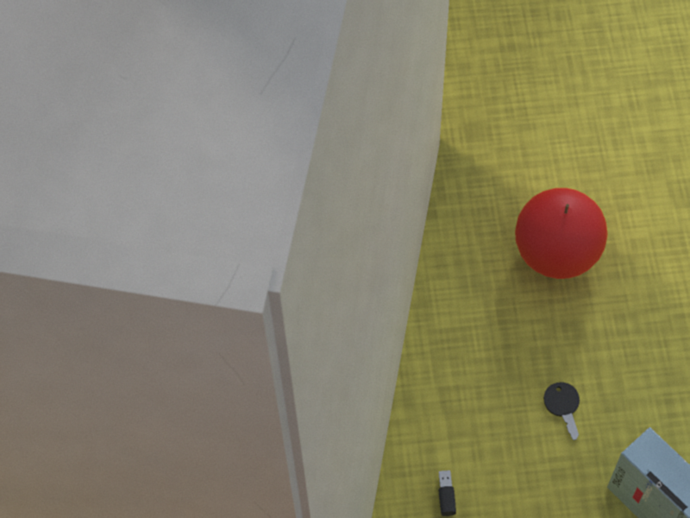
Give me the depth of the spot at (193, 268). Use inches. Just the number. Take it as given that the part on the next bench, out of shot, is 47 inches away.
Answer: 16.5
